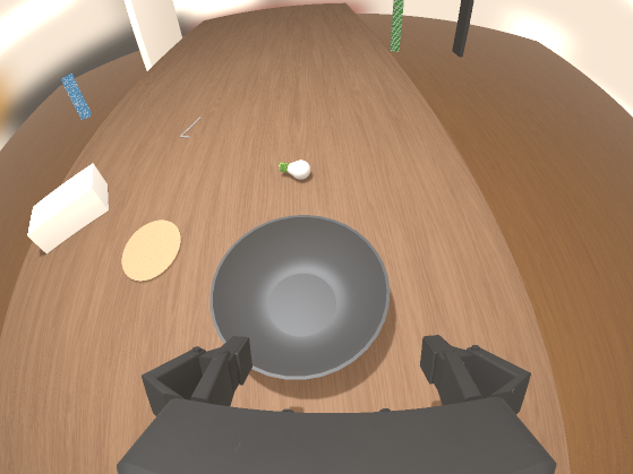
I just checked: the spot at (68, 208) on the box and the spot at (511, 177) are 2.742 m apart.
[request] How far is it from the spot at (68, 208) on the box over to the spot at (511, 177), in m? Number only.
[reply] 2.742
